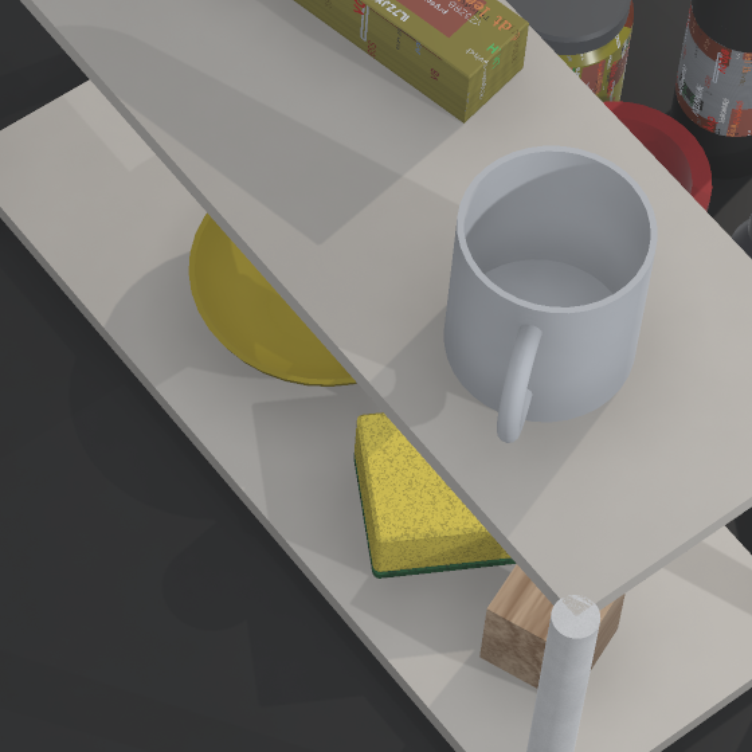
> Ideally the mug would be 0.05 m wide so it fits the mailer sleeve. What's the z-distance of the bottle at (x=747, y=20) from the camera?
I'd say 2.03 m.
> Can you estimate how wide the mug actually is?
I'd say 0.09 m.
